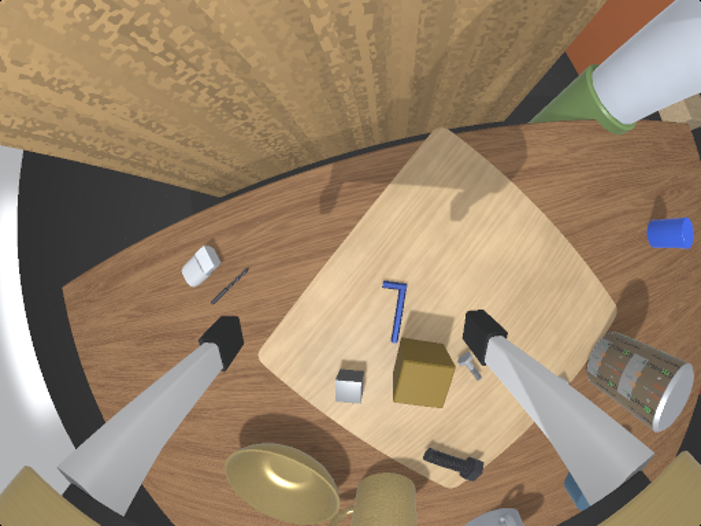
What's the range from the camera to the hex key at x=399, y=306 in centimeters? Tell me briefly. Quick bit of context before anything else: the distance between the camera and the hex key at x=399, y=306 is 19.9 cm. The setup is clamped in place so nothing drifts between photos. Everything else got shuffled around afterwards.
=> Using the given value, 19.9 cm.
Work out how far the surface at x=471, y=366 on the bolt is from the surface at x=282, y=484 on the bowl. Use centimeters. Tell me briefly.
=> 24.2 cm
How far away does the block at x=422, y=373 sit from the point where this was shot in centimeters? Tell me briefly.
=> It's 15.8 cm away.
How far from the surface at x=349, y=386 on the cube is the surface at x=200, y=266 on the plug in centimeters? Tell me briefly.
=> It comes to 15.9 cm.
